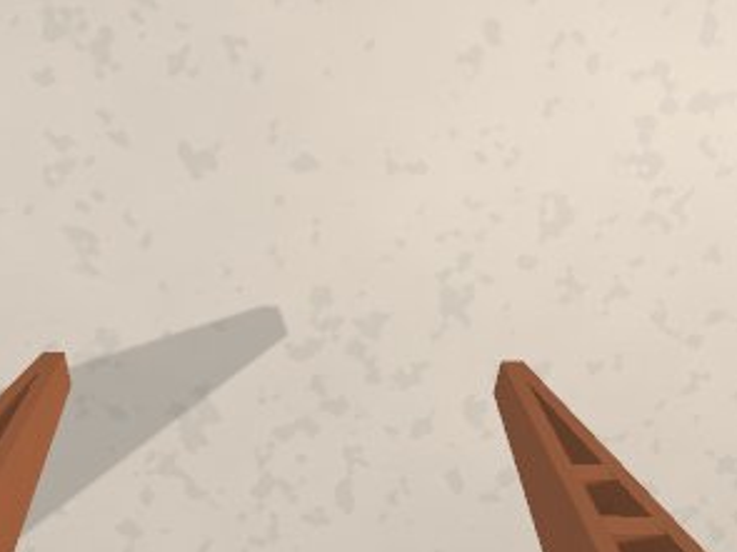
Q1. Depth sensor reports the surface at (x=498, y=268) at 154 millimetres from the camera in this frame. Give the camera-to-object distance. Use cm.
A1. 15.4 cm.

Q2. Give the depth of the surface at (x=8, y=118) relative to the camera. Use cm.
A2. That's 12 cm.

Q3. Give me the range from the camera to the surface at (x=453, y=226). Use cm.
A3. It's 14.9 cm away.

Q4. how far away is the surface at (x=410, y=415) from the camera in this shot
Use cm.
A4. 15.8 cm from the camera.

